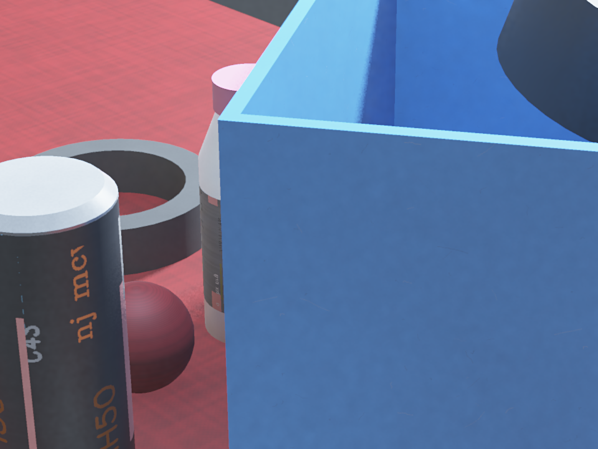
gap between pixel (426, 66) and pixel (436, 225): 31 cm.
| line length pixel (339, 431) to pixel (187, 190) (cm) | 28 |
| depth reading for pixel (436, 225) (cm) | 48 |
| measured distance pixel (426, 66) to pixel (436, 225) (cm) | 31 |
